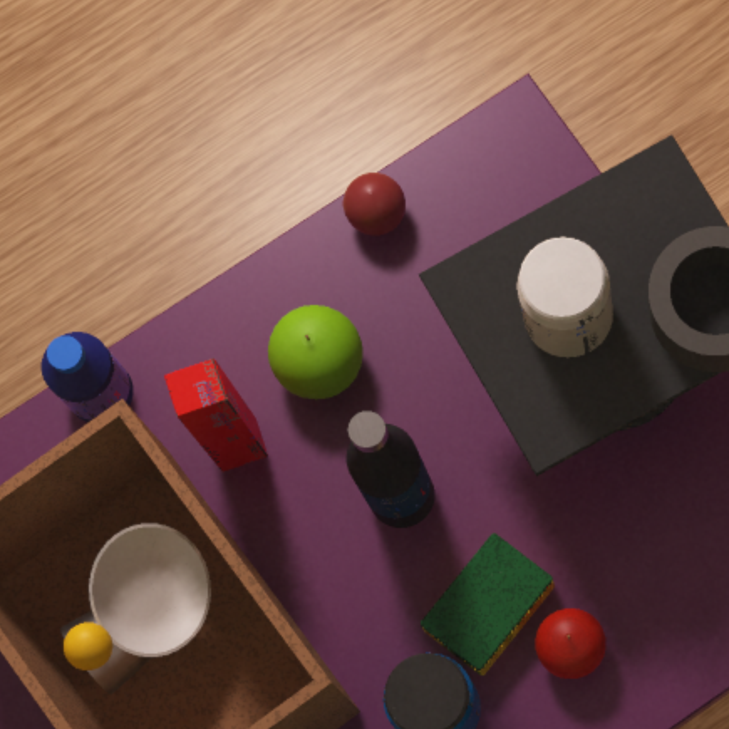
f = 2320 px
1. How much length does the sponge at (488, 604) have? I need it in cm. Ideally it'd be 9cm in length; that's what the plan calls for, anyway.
11cm
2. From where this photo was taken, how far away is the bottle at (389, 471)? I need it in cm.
193cm
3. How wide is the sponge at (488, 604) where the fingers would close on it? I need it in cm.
7cm
